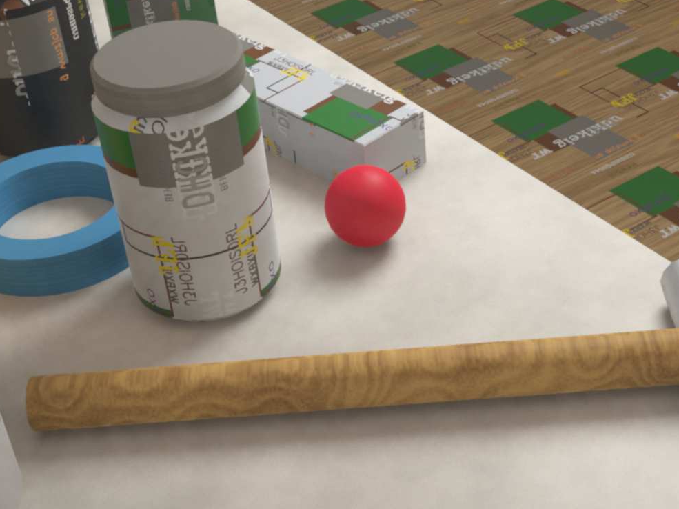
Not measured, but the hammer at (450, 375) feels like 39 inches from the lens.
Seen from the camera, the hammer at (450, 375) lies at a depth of 21.7 inches.
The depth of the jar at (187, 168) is 22.5 inches.
